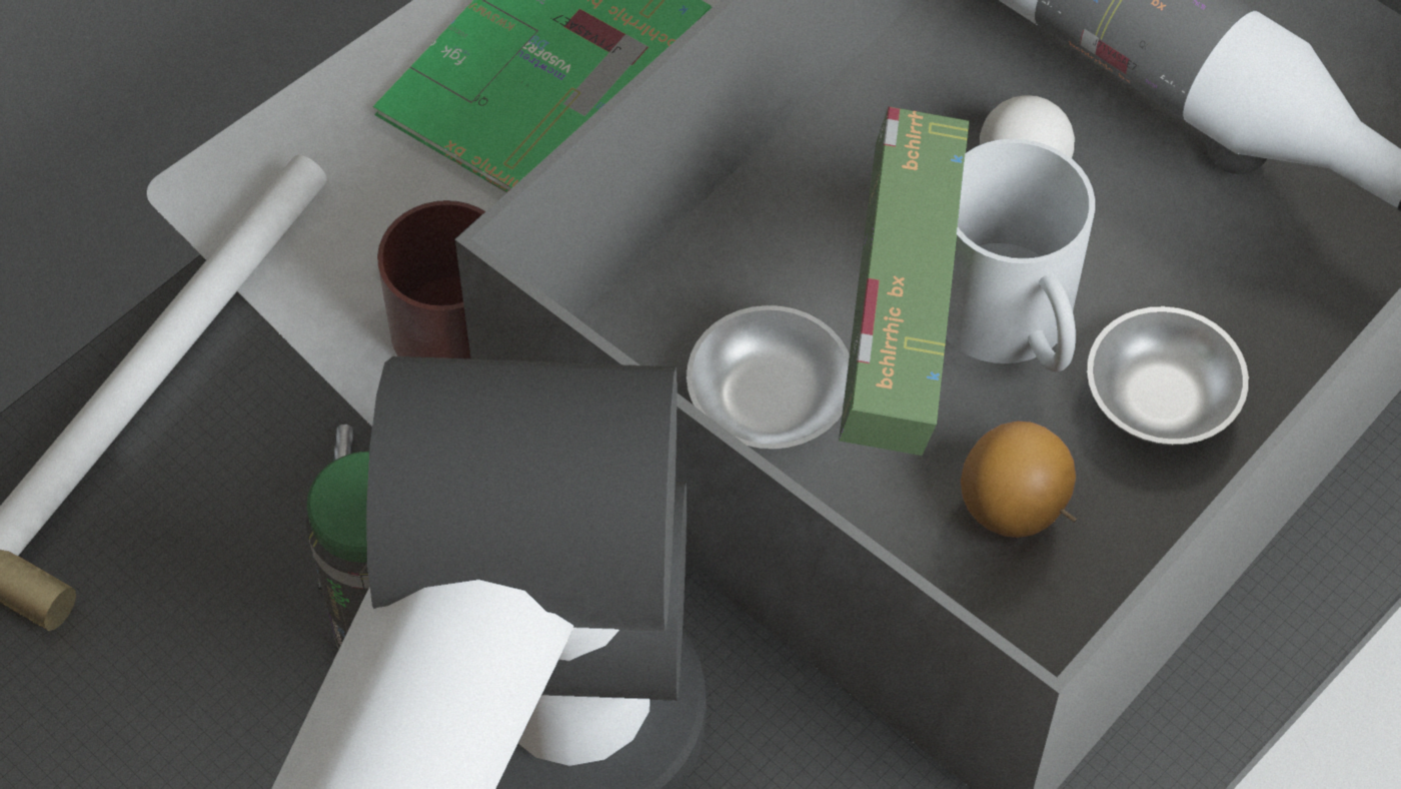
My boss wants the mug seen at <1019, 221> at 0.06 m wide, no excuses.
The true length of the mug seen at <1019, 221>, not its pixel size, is 0.13 m.
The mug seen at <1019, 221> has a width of 0.07 m.
